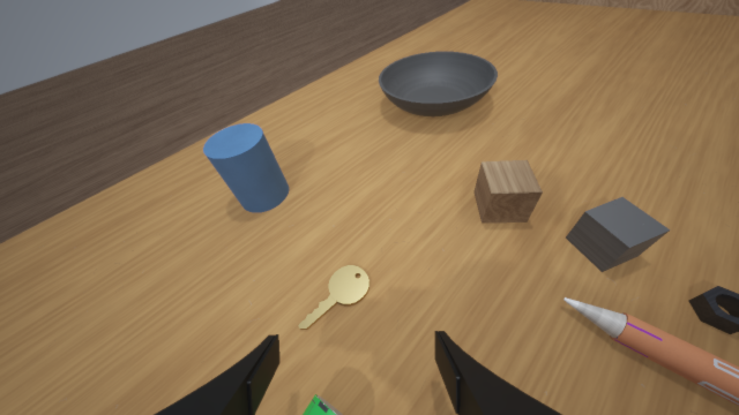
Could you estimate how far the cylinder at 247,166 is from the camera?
About 199 millimeters.

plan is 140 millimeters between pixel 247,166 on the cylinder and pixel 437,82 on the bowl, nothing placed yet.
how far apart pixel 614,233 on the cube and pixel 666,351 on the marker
About 58 millimeters.

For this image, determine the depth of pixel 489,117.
About 288 millimeters.

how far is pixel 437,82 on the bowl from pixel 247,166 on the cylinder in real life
About 256 millimeters.

